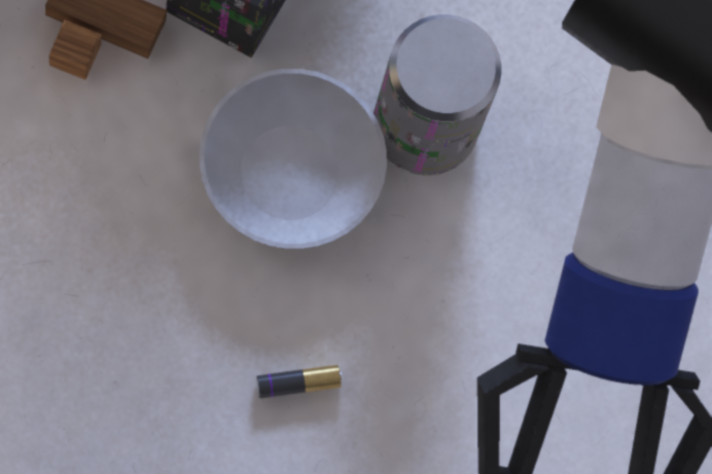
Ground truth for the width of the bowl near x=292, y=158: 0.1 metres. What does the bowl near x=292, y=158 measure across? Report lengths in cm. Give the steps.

Actual span = 10.0 cm (as stated)
So the width is 10.0 cm.
